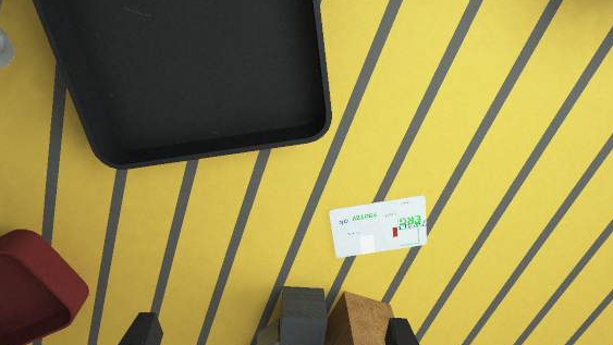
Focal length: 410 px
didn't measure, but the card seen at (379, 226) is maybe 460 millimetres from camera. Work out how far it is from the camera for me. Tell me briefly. That's 377 millimetres.
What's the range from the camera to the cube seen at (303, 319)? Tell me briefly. 368 millimetres, roughly.
